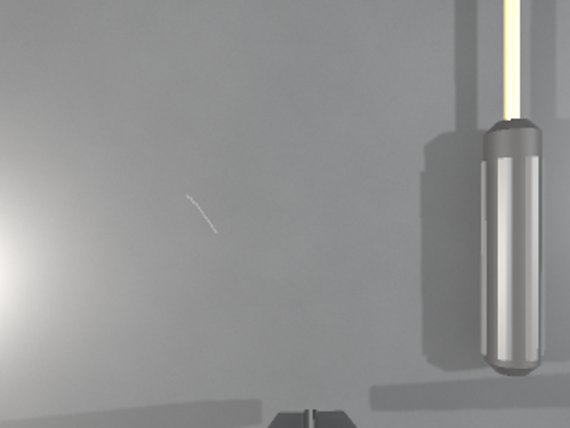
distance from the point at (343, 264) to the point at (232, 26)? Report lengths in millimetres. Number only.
73
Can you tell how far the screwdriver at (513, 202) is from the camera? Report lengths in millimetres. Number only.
120
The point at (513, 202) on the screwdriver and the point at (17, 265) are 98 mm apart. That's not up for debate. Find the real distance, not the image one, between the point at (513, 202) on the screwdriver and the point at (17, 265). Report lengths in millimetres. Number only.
98
